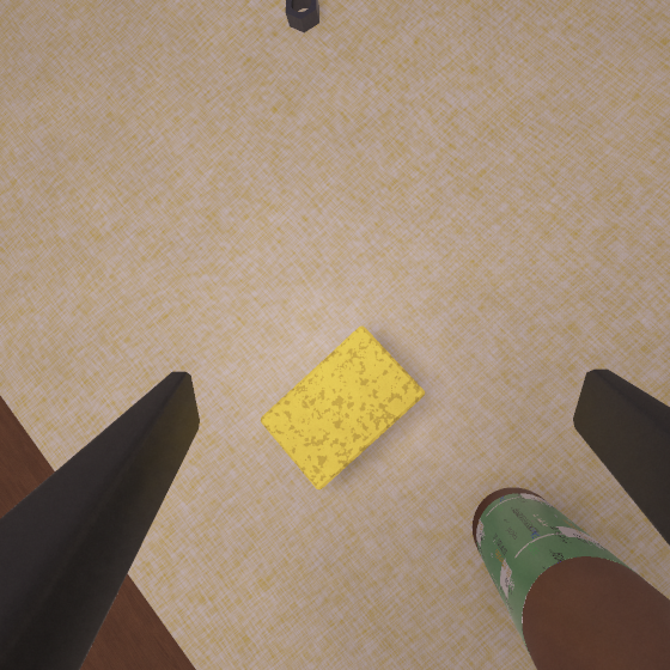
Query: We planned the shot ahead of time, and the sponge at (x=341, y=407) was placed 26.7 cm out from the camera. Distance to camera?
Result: 26.7 cm.
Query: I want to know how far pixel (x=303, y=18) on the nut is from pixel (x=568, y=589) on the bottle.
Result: Approximately 41.1 cm.
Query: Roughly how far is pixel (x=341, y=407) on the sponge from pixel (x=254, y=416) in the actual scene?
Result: Approximately 8.4 cm.
